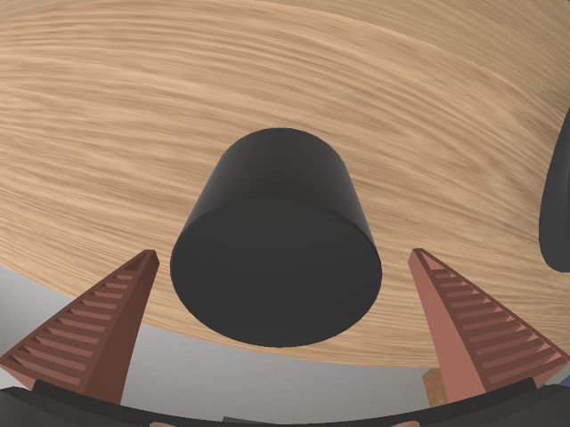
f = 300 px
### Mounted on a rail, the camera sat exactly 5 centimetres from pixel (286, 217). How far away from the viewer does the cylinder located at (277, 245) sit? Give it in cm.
5.3

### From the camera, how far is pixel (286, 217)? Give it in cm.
5

